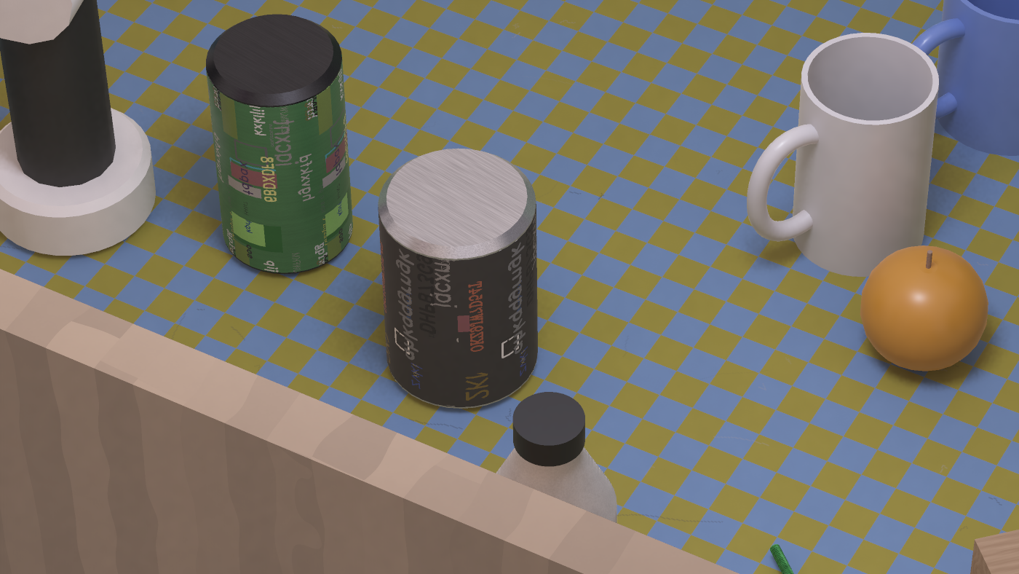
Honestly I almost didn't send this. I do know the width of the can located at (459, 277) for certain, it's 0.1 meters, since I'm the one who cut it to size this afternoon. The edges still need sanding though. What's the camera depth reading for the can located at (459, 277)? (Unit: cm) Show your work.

True span ~ 10.0 cm (as stated)
Edge pixels: (382, 279), (537, 277)
Apparent span = sqrt((537 - 382)**2 + (279 - 277)**2) = 155 px
Focal length ~ 3440 px
Depth = focal length * true span / apparent span = 3440 * 10.0 / 155 = 221.9 cm
